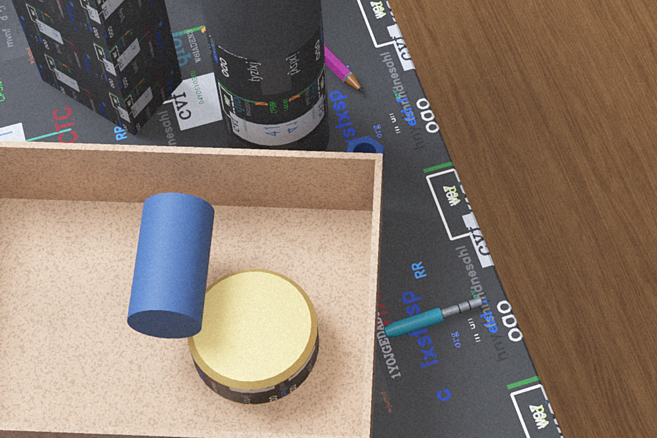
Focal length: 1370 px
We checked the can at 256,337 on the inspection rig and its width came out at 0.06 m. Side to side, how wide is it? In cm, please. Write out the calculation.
Actual span ≈ 6.0 cm (from the question)
There's nothing to calculate: the width is 6.0 cm.
